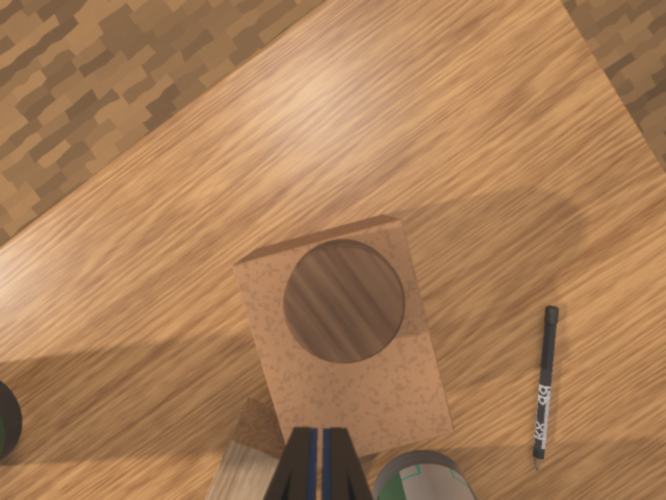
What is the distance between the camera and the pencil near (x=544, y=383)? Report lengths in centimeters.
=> 26.3 cm
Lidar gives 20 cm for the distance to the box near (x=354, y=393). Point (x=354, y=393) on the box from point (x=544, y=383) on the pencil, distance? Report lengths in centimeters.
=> 14.1 cm
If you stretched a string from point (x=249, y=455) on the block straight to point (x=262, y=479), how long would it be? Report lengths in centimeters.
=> 1.5 cm
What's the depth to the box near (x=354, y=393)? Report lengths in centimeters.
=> 20 cm
